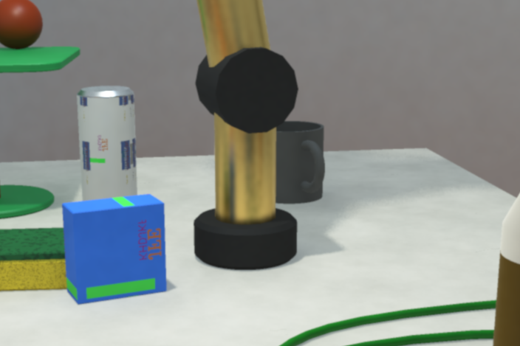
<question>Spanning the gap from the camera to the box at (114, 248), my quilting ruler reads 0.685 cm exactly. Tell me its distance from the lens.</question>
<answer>It looks closer to 0.685m, so I'd double-check that 0.685 cm.</answer>
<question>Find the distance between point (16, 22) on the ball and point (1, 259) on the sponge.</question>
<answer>About 0.366m, straight-line.</answer>
